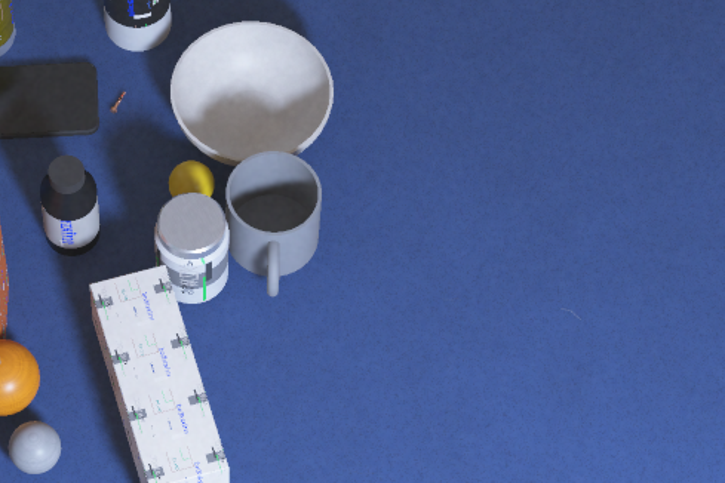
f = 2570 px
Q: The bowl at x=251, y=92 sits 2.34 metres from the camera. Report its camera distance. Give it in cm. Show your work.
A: Distance from the camera = 234.0 cm (your figure)
There's nothing to calculate: the depth is 234.0 cm.
